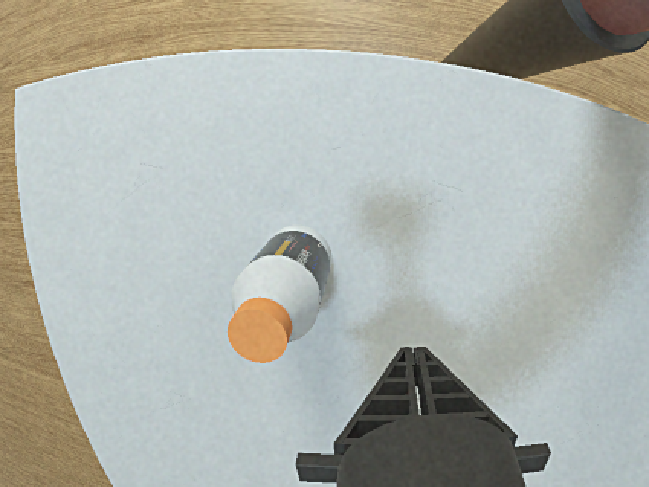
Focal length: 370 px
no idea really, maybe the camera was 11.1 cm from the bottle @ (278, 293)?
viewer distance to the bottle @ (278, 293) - 18.5 cm.
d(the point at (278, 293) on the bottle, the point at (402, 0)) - 105.1 cm.
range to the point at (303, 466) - 10.7 cm.
